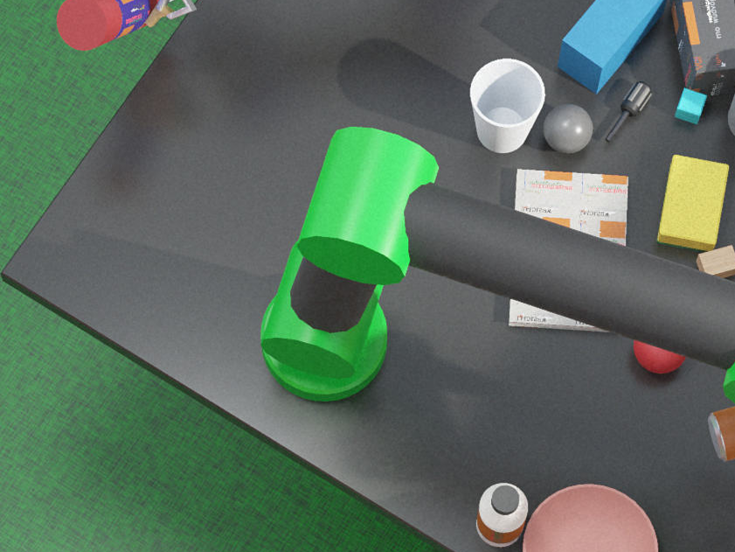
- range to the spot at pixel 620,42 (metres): 3.08
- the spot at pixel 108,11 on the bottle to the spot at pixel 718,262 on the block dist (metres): 0.75
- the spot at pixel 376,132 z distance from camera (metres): 2.56
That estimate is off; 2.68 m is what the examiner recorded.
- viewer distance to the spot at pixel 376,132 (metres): 2.68
